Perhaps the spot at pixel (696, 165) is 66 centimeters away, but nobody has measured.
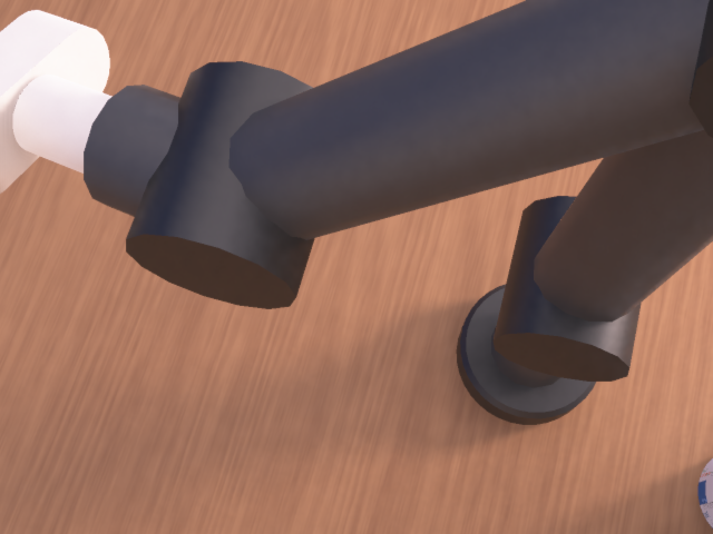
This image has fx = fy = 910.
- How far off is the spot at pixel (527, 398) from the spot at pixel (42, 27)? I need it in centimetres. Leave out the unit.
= 43.1
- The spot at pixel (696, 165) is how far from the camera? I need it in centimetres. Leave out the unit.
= 35.2
